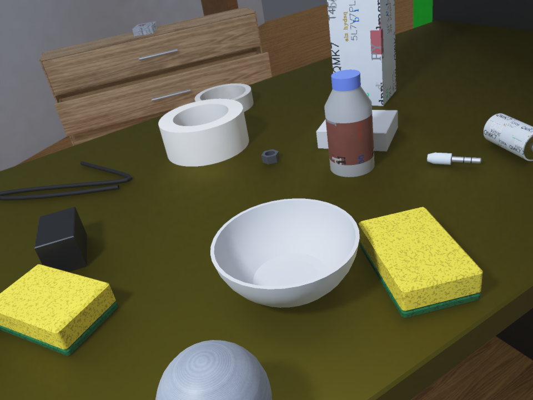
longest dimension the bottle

~12 cm

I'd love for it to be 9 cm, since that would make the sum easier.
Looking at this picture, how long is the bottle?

~12 cm

